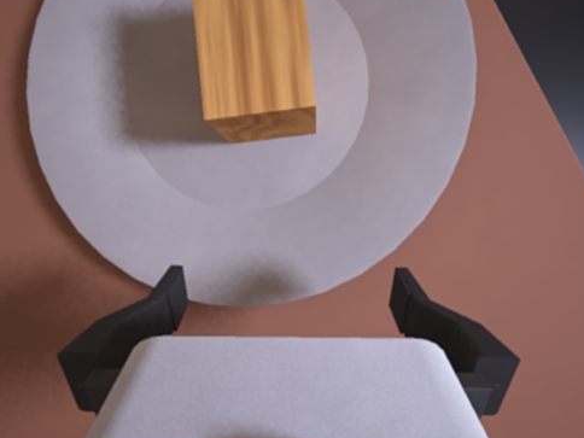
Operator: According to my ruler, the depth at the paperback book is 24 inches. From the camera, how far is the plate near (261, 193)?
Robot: 7.7 inches
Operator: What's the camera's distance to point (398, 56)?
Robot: 7.3 inches
